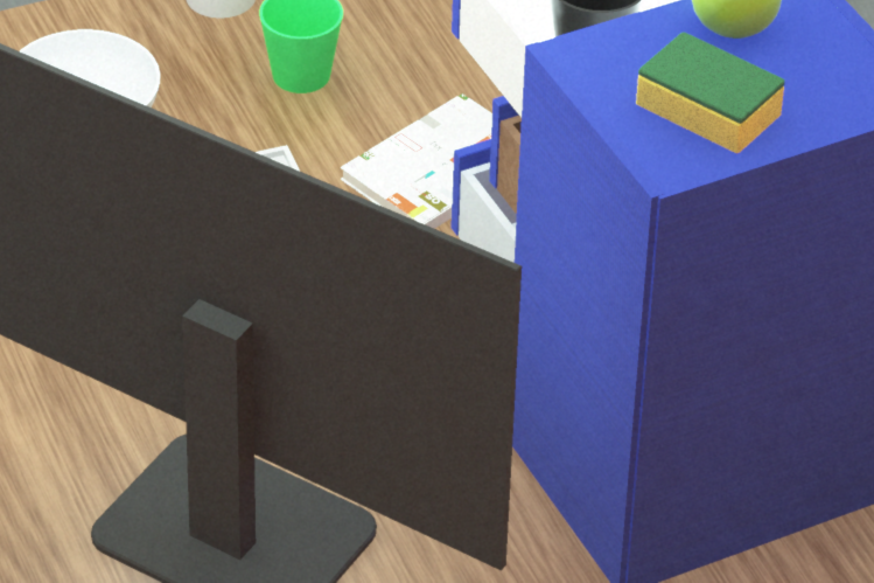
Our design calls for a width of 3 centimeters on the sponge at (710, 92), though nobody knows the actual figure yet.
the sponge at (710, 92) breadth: 7 centimeters.
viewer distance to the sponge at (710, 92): 281 centimeters.
